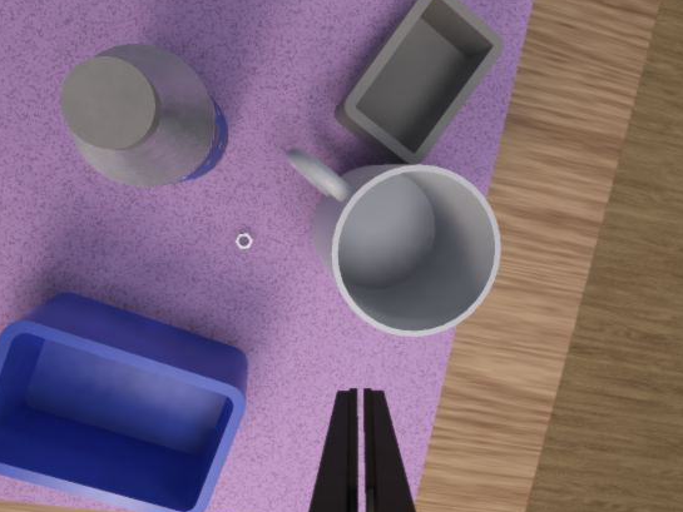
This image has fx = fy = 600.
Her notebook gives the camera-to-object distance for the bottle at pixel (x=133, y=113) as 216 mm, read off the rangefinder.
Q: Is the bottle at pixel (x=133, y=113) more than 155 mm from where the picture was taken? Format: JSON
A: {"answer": true}
